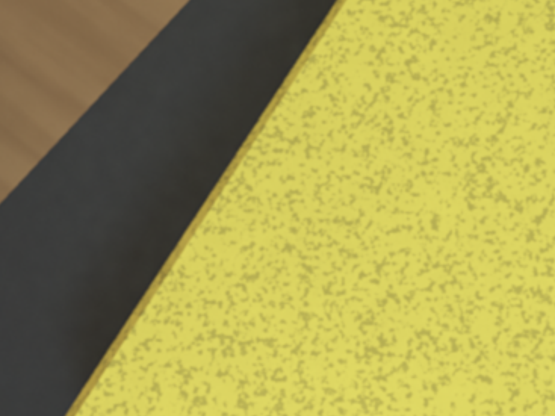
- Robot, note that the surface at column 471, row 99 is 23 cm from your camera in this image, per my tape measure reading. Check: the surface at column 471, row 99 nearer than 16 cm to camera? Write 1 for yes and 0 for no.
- 0
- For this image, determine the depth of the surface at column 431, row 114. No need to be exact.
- About 23 cm.
